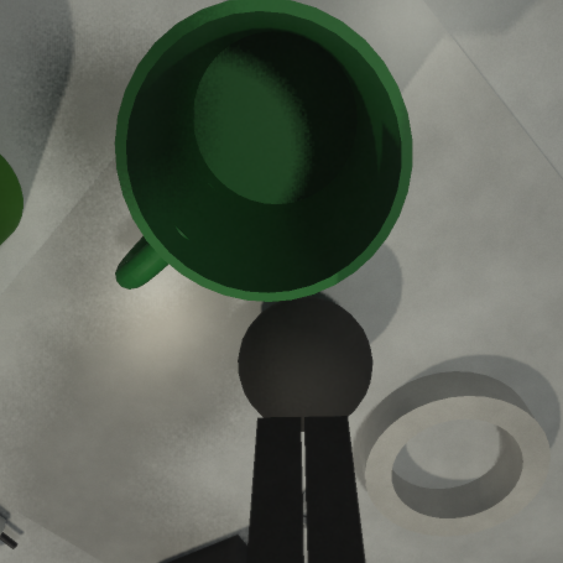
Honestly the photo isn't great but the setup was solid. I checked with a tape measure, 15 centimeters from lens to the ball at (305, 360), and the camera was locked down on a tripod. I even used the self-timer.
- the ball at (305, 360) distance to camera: 15 centimeters
